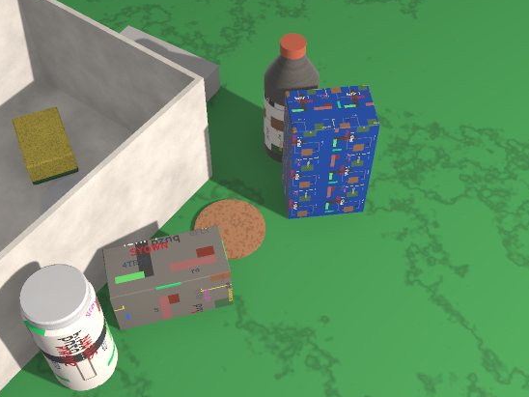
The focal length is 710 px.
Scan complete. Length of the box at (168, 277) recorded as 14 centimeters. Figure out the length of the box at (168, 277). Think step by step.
True span ≈ 14.0 cm (from the question)
So the length is 14.0 cm.
